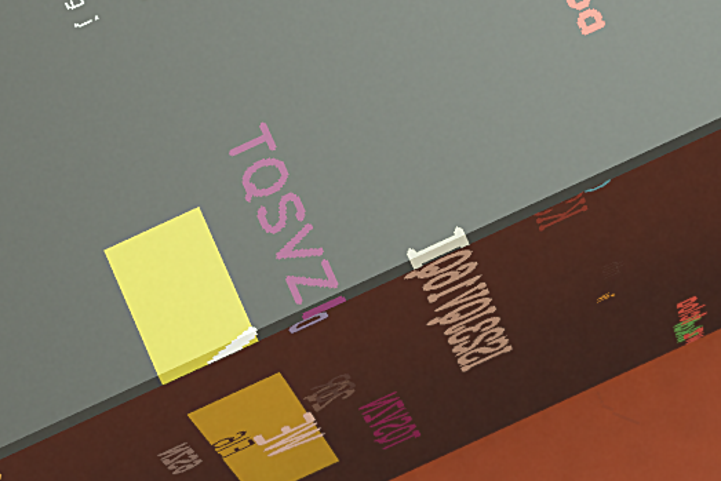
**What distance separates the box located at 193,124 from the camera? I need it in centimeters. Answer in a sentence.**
The depth at the box located at 193,124 is 38 cm.

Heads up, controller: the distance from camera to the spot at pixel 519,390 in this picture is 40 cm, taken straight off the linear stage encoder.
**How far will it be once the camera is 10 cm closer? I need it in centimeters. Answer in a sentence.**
Going by the figure you gave, it's 30 cm.

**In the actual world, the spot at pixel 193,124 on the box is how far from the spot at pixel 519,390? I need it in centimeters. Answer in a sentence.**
Going straight from the spot at pixel 193,124 on the box to the spot at pixel 519,390 covers 6 cm.

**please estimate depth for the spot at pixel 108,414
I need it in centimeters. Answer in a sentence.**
The spot at pixel 108,414 has a depth from the camera of 35 cm.

